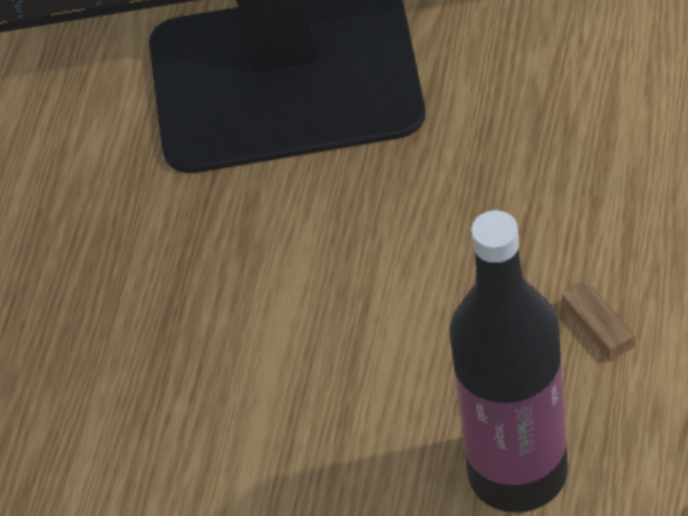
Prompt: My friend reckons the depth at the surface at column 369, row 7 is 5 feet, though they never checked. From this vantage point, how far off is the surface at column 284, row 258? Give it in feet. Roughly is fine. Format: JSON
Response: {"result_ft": 7}

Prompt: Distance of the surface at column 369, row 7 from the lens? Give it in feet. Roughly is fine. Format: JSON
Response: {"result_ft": 7}

